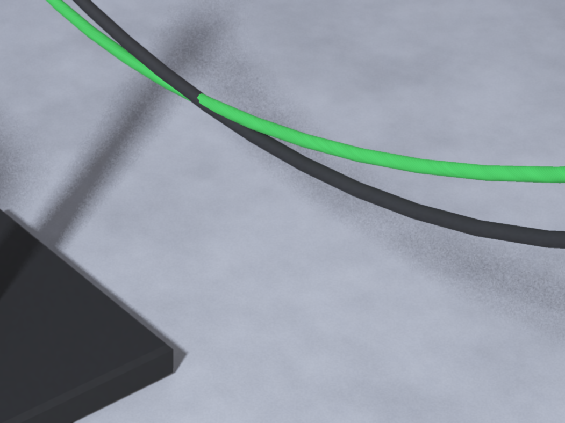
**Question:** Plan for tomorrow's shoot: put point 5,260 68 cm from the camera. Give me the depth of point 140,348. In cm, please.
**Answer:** Estimated at 58.8 centimetres.

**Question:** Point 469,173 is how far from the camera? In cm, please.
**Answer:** Depth: 35.2 centimetres.

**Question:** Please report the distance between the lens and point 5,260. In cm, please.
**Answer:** That's 63.1 centimetres.

